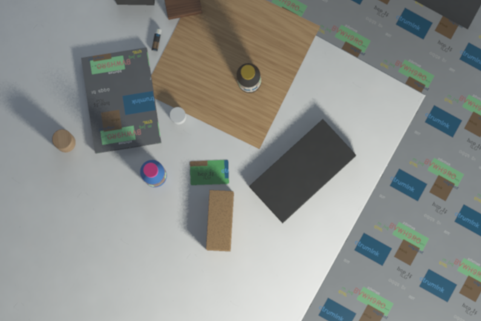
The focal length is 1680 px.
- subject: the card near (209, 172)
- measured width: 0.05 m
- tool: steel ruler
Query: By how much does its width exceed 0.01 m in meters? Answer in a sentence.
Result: That would be 0.04 m.
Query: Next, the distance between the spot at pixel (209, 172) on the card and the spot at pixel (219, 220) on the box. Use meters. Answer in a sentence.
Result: It comes to 0.12 m.
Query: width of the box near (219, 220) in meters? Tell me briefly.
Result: 0.05 m wide.
